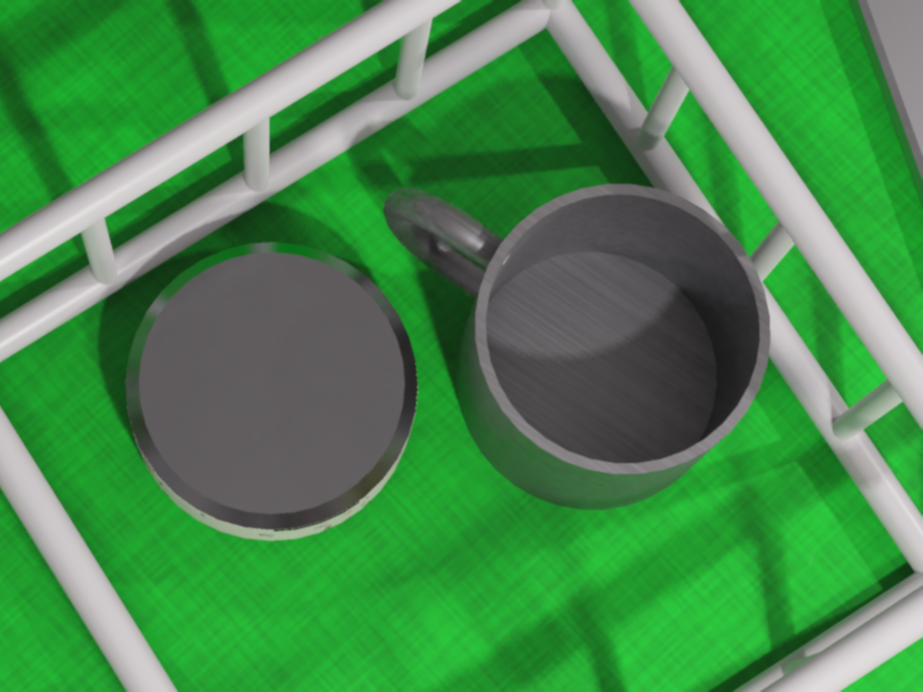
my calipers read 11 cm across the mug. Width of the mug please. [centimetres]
11 cm
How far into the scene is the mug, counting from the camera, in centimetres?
approximately 95.5 cm
